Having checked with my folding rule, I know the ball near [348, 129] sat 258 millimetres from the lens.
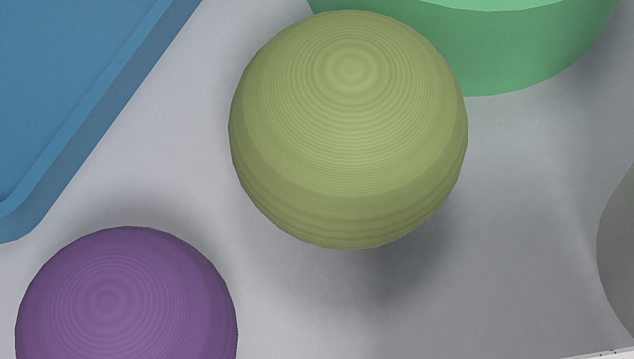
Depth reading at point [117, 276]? About 249 millimetres
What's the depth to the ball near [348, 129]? 258 millimetres
